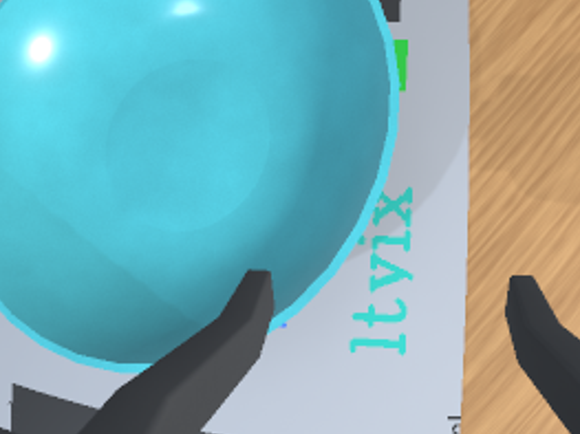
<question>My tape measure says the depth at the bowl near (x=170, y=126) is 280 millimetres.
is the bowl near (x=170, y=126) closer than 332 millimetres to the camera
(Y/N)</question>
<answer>Y</answer>
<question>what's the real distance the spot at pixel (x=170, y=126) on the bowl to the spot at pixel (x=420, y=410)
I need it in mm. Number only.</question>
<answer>181</answer>
